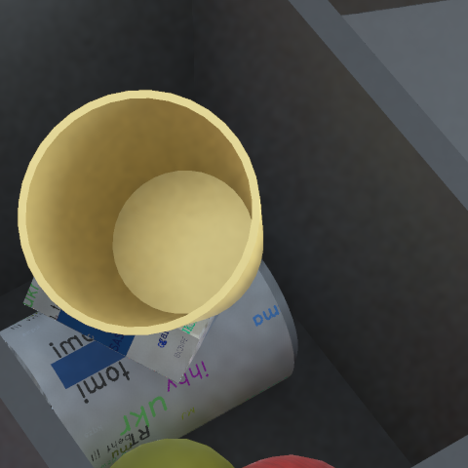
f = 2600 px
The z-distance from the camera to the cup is 103.9 centimeters.
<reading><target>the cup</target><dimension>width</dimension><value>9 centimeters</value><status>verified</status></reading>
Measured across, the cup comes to 9 centimeters.
